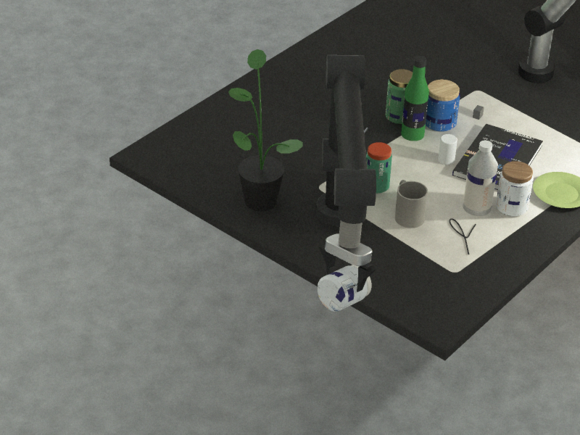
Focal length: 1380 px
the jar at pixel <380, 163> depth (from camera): 331 centimeters
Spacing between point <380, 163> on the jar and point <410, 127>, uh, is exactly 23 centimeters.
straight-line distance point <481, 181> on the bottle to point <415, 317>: 38 centimeters
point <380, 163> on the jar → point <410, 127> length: 23 centimeters
